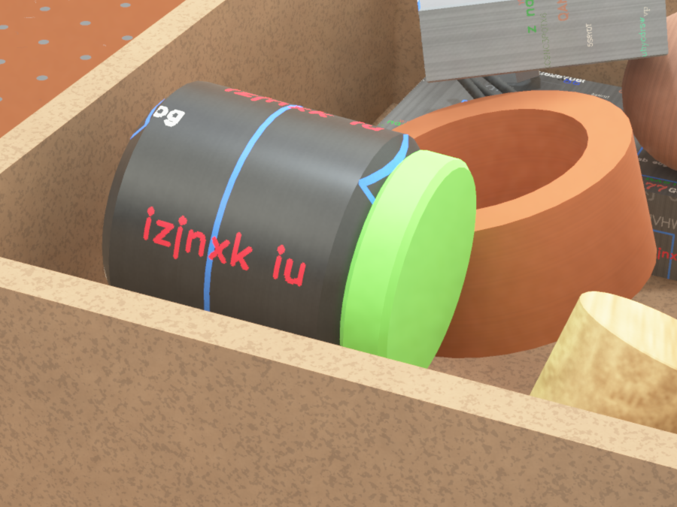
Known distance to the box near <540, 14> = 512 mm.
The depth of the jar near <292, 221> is 401 mm.
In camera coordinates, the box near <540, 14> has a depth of 512 mm.
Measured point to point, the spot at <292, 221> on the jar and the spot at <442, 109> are 137 mm apart.
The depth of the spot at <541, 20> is 513 mm.
